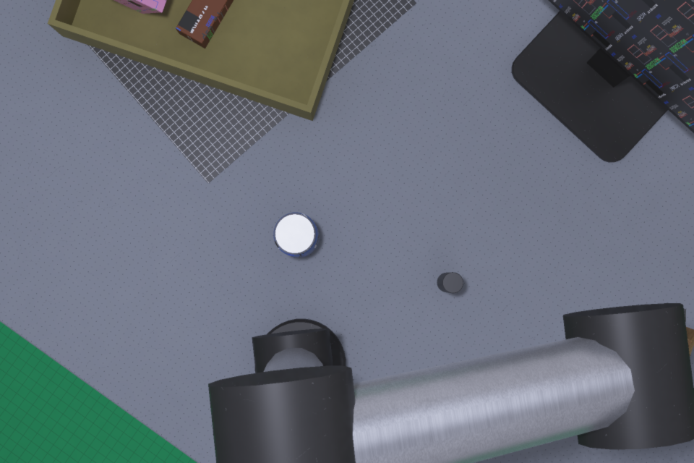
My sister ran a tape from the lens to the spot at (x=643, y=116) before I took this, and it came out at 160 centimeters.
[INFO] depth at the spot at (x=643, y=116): 160 centimeters
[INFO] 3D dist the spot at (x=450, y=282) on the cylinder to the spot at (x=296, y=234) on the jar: 24.7 centimeters
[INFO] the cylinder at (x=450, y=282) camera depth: 150.3 centimeters
